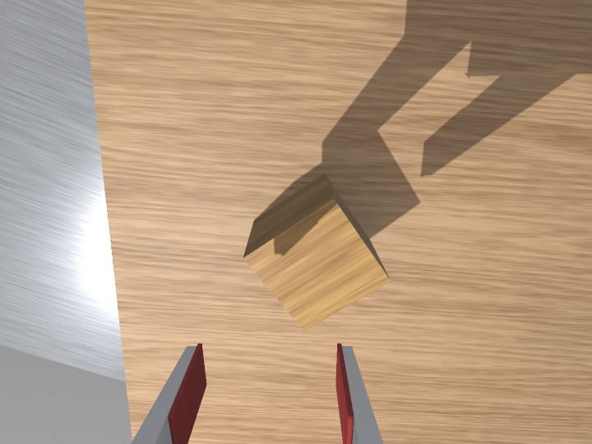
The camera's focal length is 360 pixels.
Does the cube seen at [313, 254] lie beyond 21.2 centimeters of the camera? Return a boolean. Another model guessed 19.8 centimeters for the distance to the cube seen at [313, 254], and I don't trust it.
false
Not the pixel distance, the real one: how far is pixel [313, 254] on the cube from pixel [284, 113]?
Roughly 7.6 centimeters in a straight line.
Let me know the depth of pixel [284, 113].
Its depth is about 18.3 centimeters.
